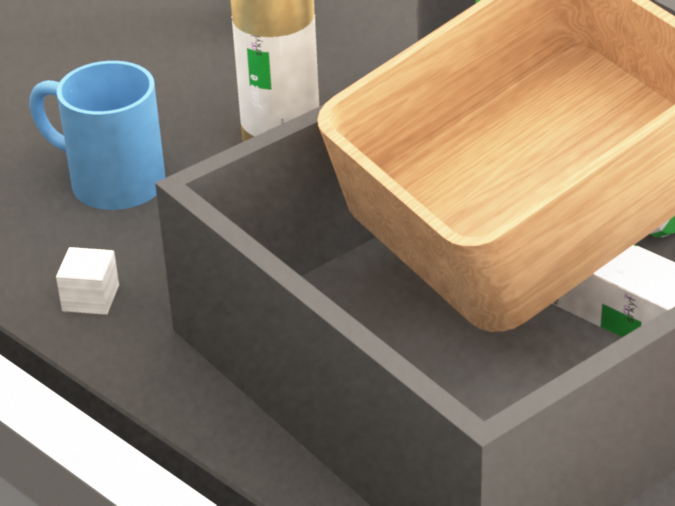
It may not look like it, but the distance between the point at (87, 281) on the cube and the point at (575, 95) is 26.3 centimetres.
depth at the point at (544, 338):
86.8 centimetres
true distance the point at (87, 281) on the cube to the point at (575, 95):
26.3 centimetres
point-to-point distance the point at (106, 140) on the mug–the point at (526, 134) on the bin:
22.7 centimetres
